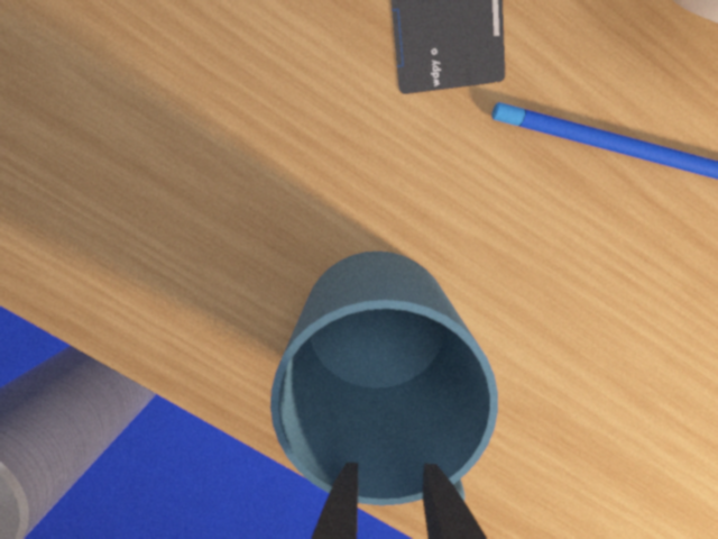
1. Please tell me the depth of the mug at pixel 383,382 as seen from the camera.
9.9 inches
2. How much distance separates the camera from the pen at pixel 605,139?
8.4 inches
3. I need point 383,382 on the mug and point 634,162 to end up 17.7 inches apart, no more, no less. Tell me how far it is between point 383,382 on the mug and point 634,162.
7.2 inches
